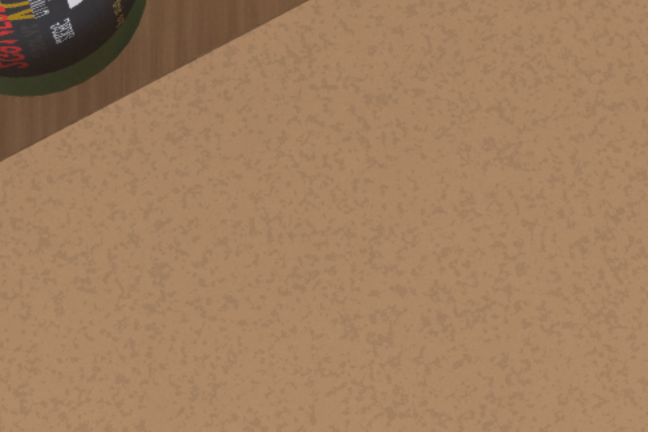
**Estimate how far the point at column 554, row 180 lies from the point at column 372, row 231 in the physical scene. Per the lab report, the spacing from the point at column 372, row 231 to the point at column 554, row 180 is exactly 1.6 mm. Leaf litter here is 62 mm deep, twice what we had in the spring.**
That 1.6 mm doesn't fit this picture. I'd estimate 41 mm.

